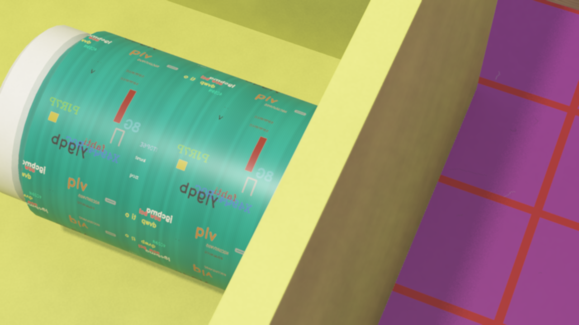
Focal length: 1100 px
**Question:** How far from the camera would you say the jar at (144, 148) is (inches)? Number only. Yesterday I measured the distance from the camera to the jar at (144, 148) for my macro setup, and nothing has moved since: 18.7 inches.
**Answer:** 18.7

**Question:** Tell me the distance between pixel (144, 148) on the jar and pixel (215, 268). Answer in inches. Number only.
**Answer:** 2.4

